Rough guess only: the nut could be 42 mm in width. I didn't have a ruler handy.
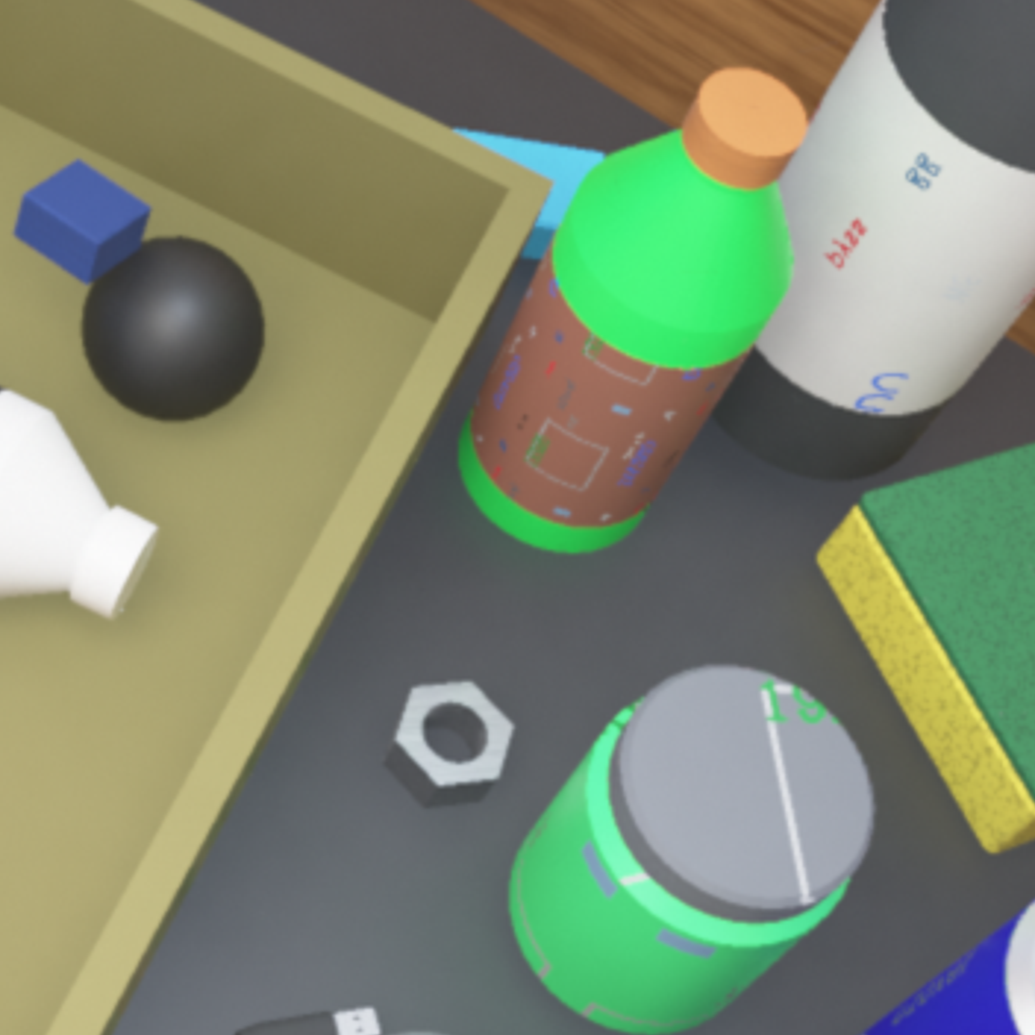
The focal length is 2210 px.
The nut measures 33 mm across.
